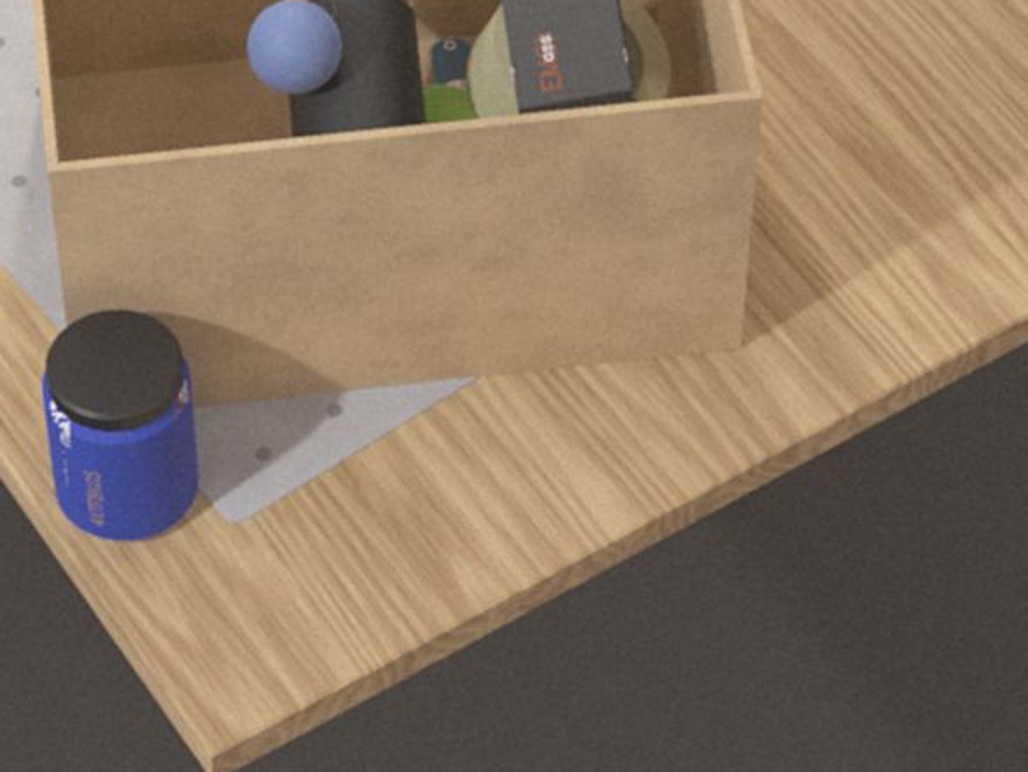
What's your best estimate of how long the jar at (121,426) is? Approximately 0.13 m.
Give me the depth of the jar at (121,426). Estimated at 2.19 m.
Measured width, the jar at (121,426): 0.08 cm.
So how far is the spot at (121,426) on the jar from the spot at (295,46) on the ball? roughly 0.23 m
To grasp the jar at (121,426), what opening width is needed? About 0.08 m, going by the photo. Is 0.08 cm a typo?
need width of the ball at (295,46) Maybe 0.05 m.
